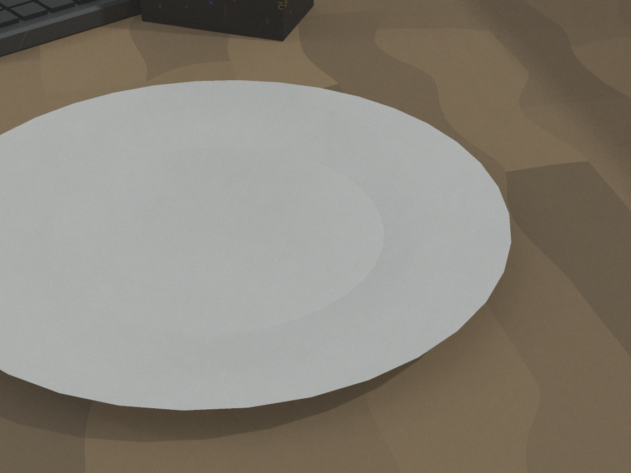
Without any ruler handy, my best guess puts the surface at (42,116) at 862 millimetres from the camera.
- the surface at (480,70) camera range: 639 millimetres
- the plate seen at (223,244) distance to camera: 482 millimetres
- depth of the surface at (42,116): 558 millimetres
